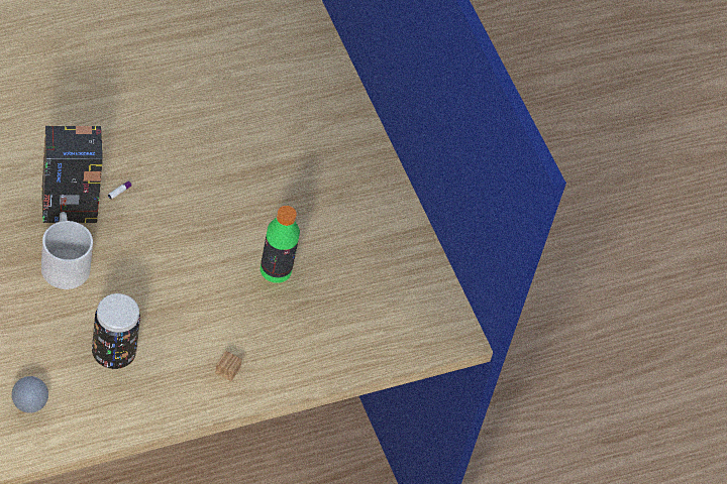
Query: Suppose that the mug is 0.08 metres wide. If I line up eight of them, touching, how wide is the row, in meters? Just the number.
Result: 0.64
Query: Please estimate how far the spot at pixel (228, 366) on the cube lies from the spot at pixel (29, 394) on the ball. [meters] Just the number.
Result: 0.33
